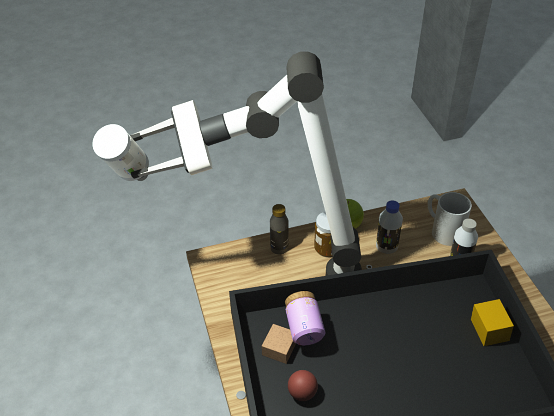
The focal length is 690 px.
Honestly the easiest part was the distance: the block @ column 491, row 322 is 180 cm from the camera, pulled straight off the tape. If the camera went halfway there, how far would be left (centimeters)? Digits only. 90
